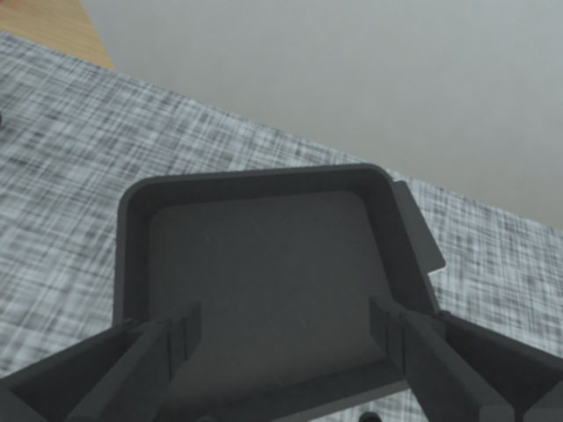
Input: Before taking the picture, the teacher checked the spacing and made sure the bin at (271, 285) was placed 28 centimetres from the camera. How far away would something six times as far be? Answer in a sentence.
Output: That comes to 168 centimetres.
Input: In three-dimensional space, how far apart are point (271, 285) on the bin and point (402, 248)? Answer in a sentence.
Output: The segment joining point (271, 285) on the bin and point (402, 248) has a length of 15.7 centimetres.
